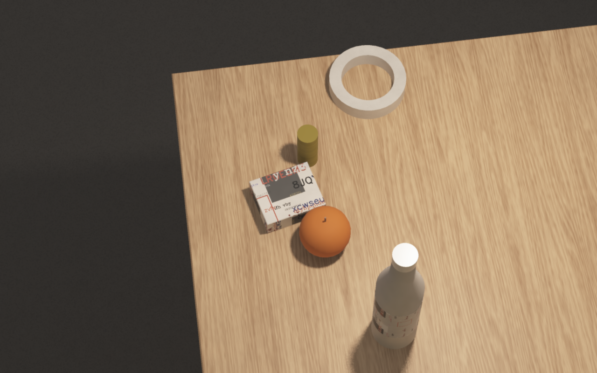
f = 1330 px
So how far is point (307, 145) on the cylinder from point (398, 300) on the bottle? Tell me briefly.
Straight line: 1 foot.
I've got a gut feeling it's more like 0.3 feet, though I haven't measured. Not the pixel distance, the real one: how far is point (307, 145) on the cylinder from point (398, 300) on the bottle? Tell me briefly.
About 1 foot, straight-line.
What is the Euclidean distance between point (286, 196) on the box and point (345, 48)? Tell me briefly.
My estimate is 3.9 feet.
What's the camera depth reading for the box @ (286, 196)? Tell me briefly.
The box @ (286, 196) sits about 5.9 feet away.
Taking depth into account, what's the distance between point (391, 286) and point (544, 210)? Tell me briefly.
It's about 1.1 feet.
